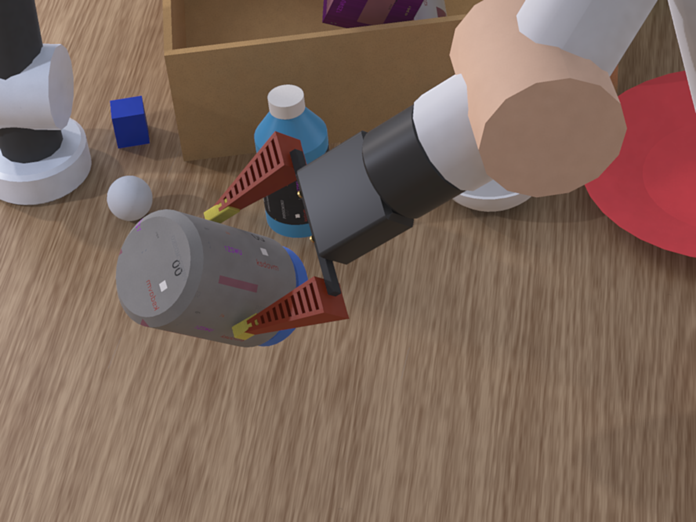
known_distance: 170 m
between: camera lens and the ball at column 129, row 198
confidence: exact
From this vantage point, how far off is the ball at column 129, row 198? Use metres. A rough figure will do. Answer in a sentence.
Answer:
About 1.6 m, going by the photo. Is 170 m a typo?
